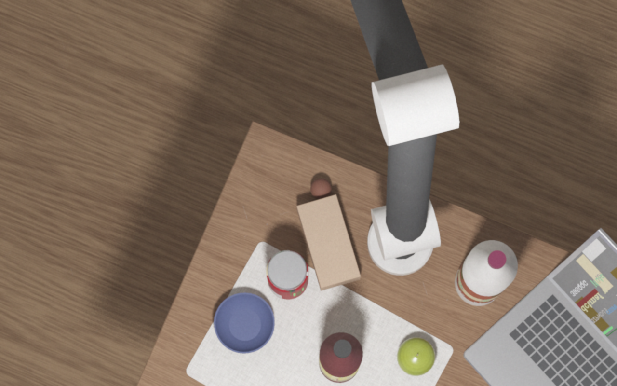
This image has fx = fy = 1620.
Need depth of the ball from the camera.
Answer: 301 centimeters
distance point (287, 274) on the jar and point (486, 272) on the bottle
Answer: 36 centimeters
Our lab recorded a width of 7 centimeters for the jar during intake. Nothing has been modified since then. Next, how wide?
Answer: 7 centimeters
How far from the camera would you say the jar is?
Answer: 273 centimeters
